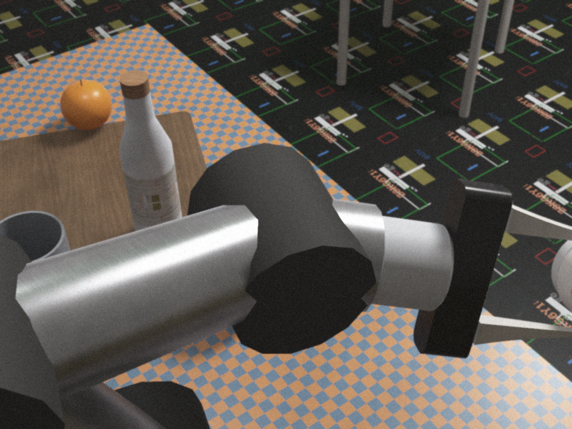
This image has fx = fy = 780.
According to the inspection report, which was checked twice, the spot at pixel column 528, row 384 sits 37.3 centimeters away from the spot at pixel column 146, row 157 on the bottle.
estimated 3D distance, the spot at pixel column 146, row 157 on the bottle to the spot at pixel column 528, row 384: 37.3 centimeters
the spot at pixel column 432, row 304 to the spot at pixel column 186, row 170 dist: 44.3 centimeters
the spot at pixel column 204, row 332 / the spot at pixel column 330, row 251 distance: 7.7 centimeters
